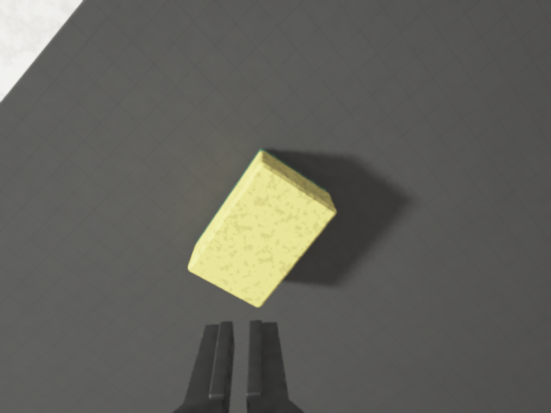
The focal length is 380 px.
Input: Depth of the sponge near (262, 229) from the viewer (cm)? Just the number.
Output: 23.9
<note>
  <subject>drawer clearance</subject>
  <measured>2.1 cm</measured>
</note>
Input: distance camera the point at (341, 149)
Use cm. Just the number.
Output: 25.9
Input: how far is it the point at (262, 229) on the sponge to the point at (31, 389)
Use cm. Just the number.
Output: 26.9
